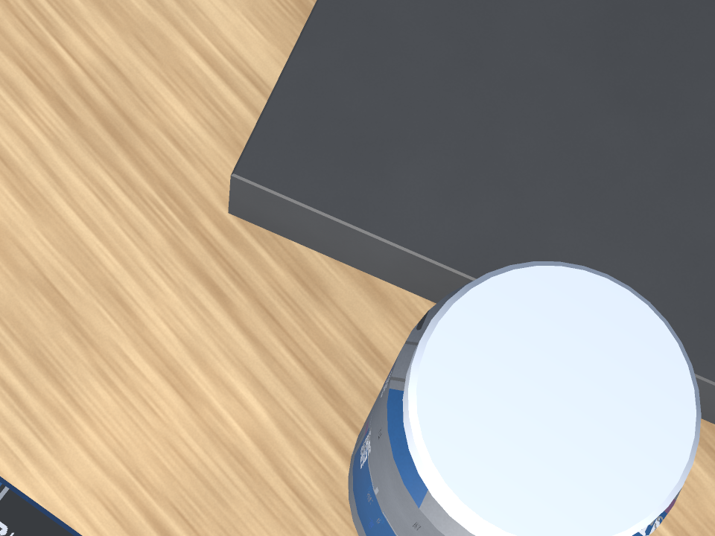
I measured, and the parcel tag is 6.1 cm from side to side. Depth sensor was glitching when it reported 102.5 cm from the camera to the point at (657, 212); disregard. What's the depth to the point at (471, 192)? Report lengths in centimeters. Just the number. 54.3
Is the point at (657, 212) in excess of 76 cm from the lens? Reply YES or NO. NO.
